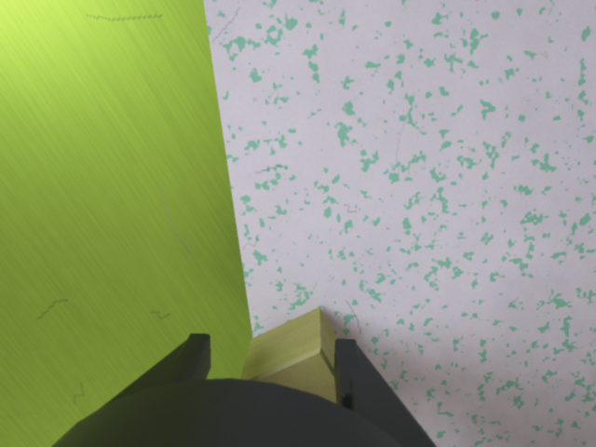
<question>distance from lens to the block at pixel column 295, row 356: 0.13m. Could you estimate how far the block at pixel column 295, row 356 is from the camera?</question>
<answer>0.13m</answer>
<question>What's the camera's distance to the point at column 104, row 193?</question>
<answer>0.148m</answer>
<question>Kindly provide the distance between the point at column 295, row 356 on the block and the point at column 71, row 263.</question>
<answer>0.092m</answer>
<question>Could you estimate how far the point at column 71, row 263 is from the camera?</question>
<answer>0.156m</answer>
